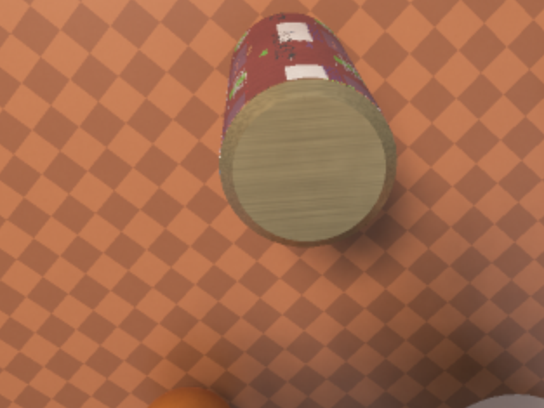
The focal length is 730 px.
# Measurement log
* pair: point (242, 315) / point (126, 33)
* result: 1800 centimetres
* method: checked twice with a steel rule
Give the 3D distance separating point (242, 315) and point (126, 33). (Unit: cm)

That 1800 centimetres doesn't fit this picture. I'd estimate 15.5 centimetres.

